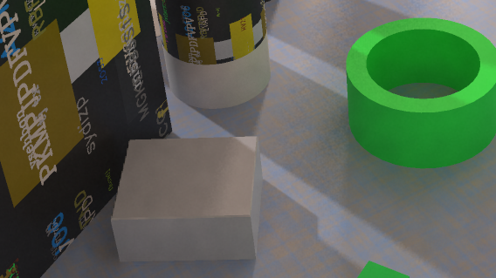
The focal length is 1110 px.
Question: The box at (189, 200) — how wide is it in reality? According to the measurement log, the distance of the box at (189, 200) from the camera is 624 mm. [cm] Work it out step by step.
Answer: Depth = 62.4 cm (from the question)
Edge pixels: (116, 200), (261, 197)
Apparent size = √((261 - 116)² + (200 - 197)²) = 145 px
Actual size = depth × apparent size / focal length = 62.4 × 145 / 1110 = 8.2 cm
